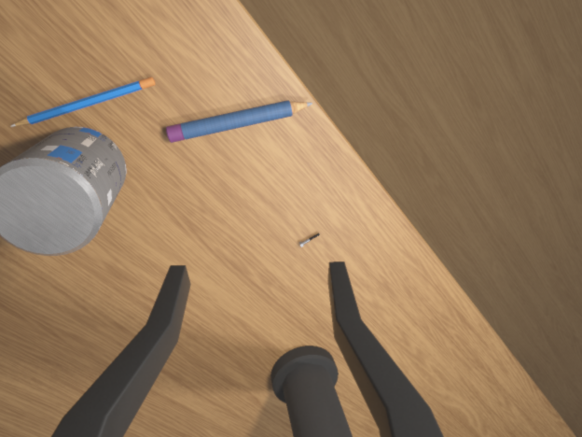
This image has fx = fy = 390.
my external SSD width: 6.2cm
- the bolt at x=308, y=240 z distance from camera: 44.6cm
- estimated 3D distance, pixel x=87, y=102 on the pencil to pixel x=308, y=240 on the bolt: 25.6cm
